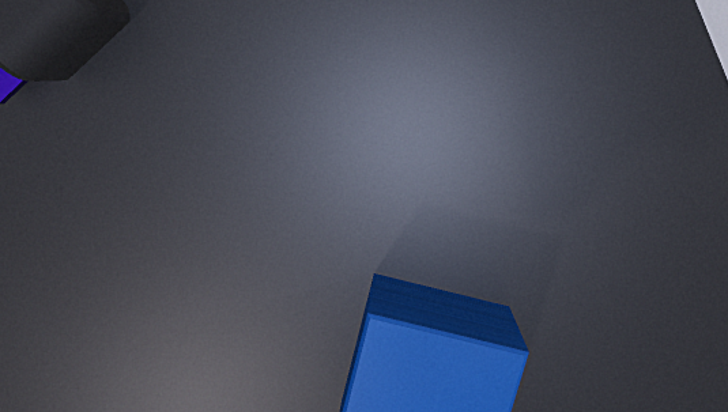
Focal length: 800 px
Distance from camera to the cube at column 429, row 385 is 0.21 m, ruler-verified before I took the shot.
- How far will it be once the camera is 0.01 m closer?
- 0.2 m
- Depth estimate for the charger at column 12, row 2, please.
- 0.205 m
